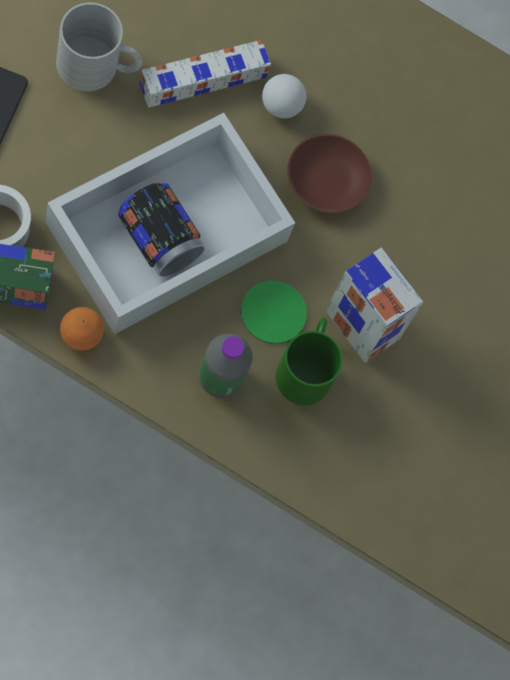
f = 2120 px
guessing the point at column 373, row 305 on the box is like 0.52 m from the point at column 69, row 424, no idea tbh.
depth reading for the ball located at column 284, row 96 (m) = 3.18
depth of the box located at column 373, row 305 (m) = 2.97
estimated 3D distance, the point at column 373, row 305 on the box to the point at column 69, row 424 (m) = 0.94
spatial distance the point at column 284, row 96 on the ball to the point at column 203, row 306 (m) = 0.34
